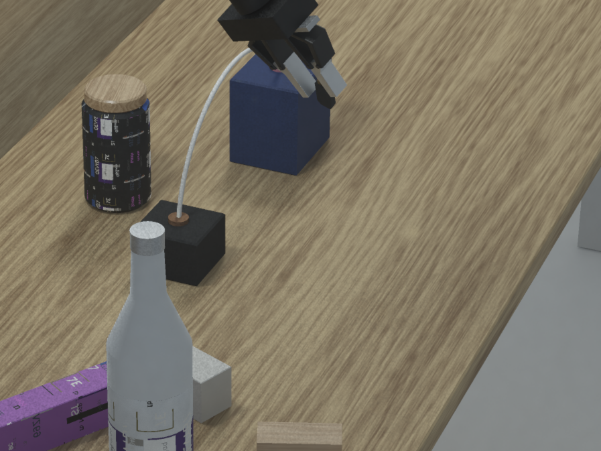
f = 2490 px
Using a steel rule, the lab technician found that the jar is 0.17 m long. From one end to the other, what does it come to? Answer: 0.17 m
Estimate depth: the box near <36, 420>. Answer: 2.62 m
